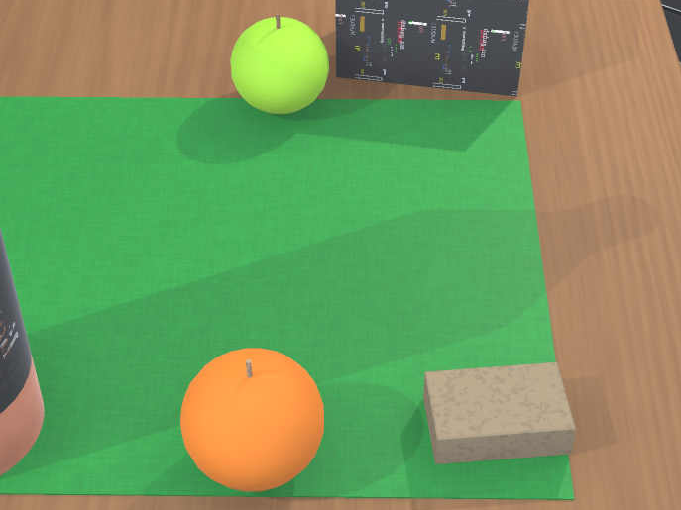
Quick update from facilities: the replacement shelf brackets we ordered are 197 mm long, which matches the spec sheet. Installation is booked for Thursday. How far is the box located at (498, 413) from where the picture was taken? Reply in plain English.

The distance from the camera to the box located at (498, 413) is 648 mm.

